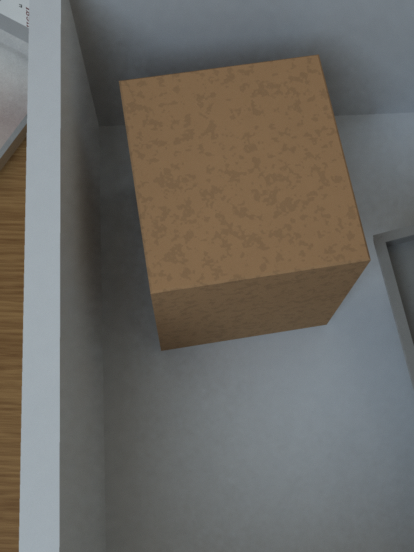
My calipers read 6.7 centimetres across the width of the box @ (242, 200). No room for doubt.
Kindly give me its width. 6.7 centimetres
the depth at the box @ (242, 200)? around 22.6 centimetres
